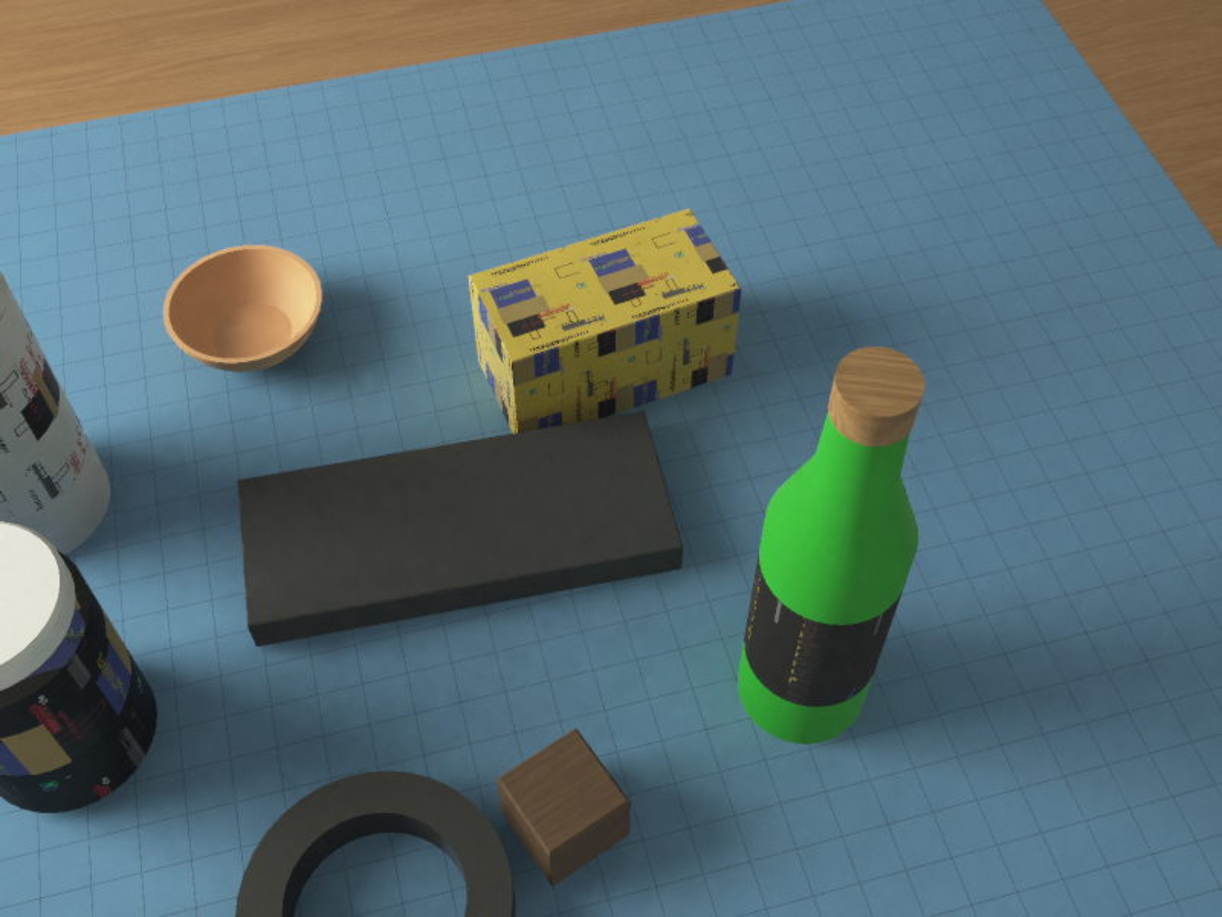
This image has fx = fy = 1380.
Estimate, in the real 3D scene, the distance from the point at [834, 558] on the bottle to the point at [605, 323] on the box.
8.7 inches.
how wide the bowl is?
3.3 inches.
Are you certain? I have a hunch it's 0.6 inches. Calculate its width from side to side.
3.3 inches.
